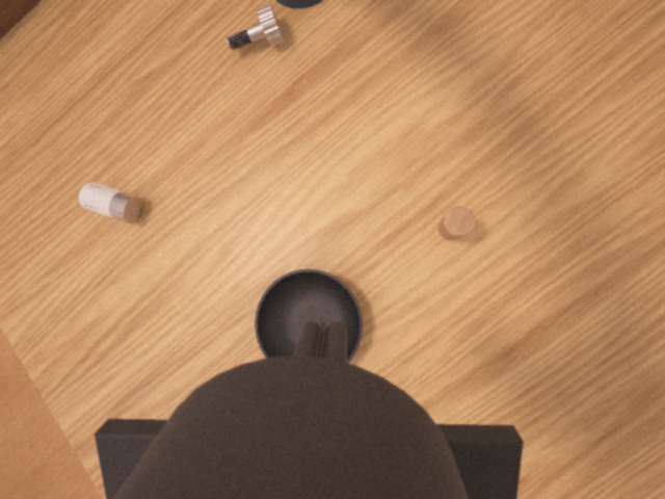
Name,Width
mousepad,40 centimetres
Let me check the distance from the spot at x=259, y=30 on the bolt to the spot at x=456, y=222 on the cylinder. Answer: Approx. 29.9 centimetres.
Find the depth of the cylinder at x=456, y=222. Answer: Approx. 34.9 centimetres.
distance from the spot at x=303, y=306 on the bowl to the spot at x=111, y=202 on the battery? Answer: Approx. 24.4 centimetres.
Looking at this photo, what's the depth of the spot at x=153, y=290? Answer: Approx. 45.1 centimetres.
